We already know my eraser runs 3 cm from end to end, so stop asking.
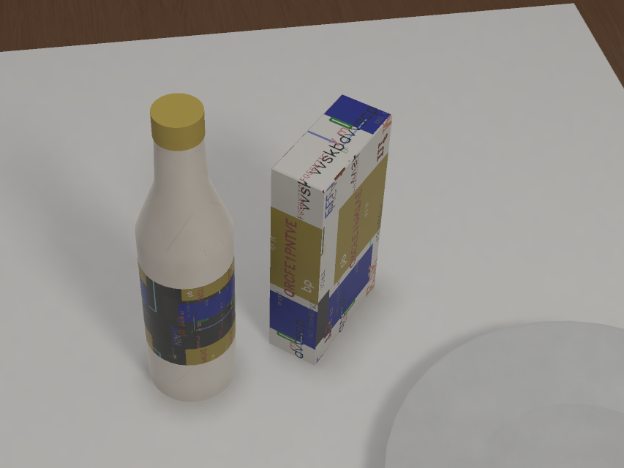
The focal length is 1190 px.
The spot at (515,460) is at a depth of 78 cm.
